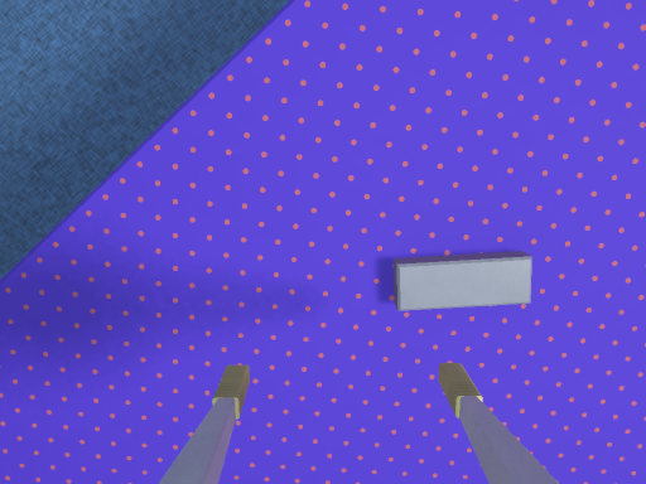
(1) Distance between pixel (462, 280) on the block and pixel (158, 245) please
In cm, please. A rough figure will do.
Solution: About 16 cm.
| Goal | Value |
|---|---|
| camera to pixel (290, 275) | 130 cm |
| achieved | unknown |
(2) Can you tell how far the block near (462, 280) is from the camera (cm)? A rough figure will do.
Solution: Approximately 23 cm.
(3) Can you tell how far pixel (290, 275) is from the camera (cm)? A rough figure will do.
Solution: 25 cm from the camera.
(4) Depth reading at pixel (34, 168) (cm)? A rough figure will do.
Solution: About 88 cm from the camera.
